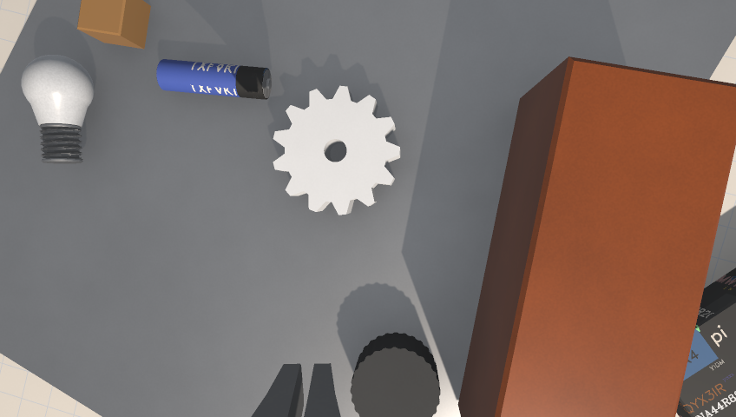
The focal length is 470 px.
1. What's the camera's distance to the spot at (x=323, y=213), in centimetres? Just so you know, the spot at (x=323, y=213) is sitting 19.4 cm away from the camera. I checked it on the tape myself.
19.4 centimeters.
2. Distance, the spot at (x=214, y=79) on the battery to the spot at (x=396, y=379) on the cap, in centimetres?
13.3 centimeters.
